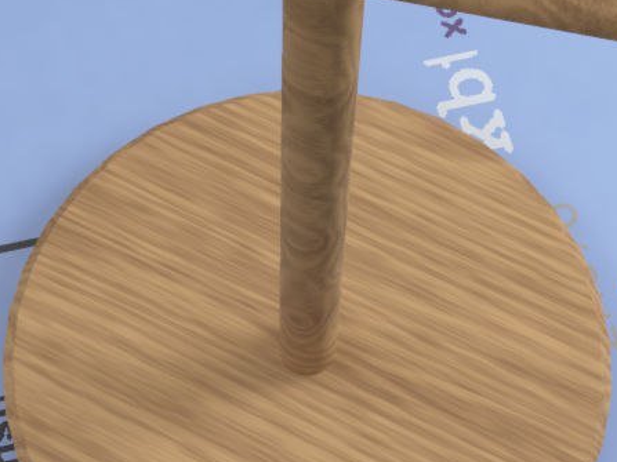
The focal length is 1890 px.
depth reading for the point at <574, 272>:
483 millimetres
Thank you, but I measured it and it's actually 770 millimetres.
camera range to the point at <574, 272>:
770 millimetres
